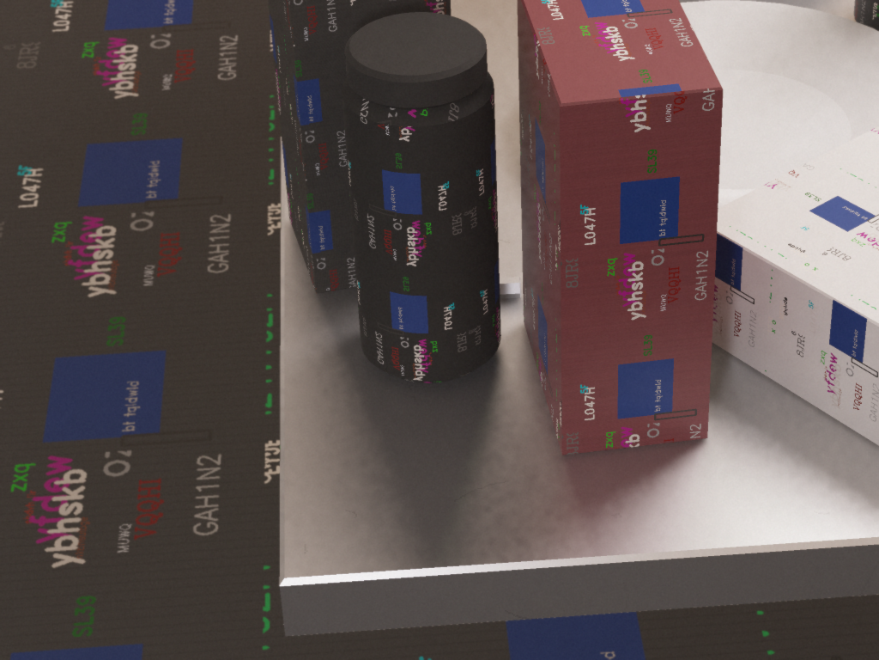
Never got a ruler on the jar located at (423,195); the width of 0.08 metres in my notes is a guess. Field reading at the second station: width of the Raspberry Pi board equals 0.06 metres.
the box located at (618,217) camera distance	0.78 metres
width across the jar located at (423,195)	0.06 metres
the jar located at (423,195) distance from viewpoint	0.82 metres
